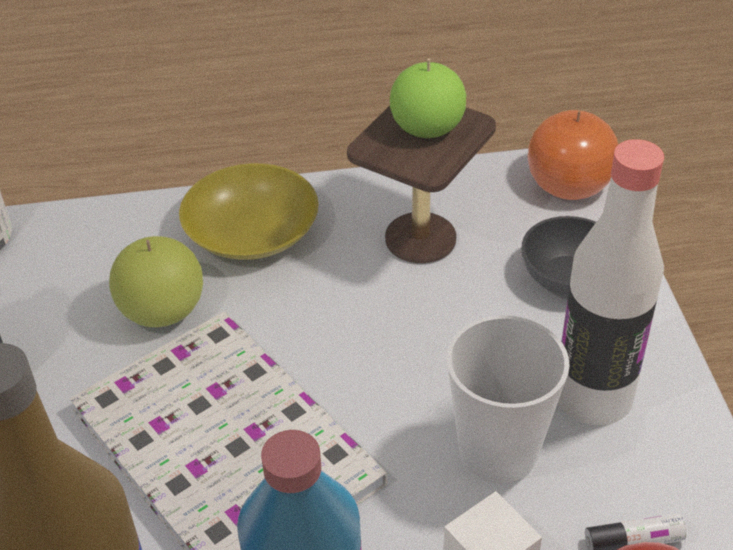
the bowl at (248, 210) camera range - 100.2 cm.
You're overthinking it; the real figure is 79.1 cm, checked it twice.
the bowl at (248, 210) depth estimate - 79.1 cm.
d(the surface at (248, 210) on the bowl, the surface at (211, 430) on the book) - 20.2 cm.
